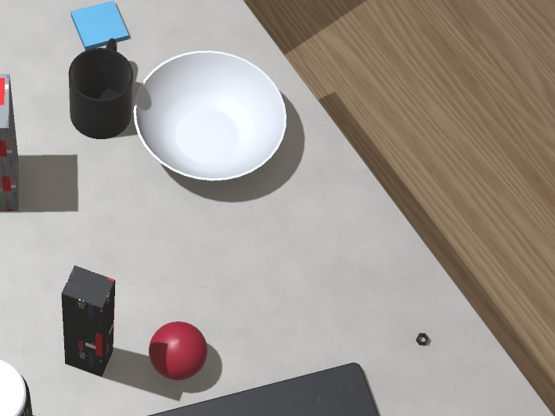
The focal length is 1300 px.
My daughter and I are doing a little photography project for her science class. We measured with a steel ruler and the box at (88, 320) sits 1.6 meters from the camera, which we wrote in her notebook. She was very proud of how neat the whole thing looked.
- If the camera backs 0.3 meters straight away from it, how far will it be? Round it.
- 1.9 meters
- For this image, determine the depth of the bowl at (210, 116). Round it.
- 2 meters
